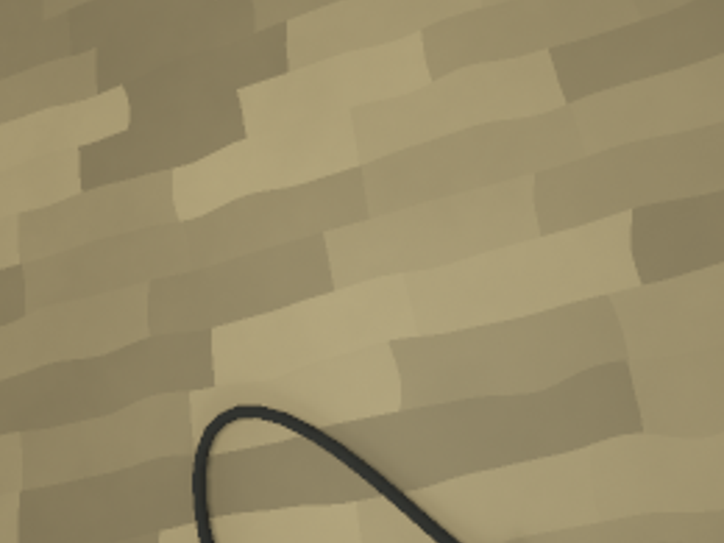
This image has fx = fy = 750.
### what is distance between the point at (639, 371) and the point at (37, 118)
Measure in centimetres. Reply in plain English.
approx 31.9 cm

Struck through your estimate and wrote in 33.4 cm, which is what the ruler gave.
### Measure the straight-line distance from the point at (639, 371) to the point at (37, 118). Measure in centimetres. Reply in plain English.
33.4 cm

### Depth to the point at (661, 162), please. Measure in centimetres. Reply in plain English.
29.2 cm.

